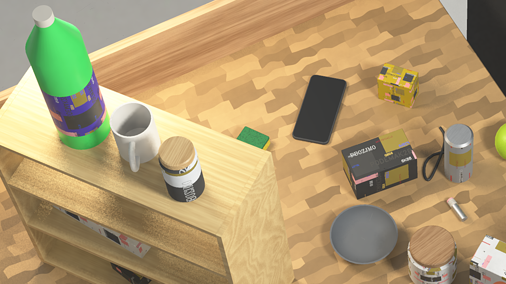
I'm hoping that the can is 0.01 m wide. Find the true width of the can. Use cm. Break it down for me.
Distance from the camera ≈ 279.6 cm
Edges: (444, 153), (472, 153)
Size in pixels = 472 − 444 = 28 px
Focal length ≈ 1520 px
Real size = distance from the camera × size in pixels / focal length = 279.6 × 28 / 1520 = 5.2 cm
